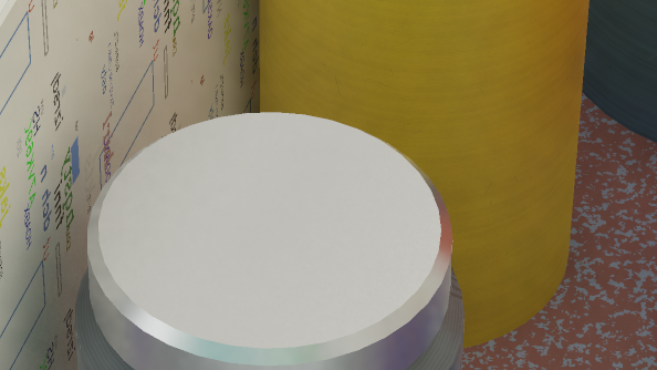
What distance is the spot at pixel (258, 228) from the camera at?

57.8 cm

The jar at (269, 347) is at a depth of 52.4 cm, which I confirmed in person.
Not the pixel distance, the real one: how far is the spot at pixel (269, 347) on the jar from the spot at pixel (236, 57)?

14.3 cm

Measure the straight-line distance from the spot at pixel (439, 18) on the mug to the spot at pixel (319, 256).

9.4 cm

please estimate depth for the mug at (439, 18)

62.1 cm

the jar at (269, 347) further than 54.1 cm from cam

No

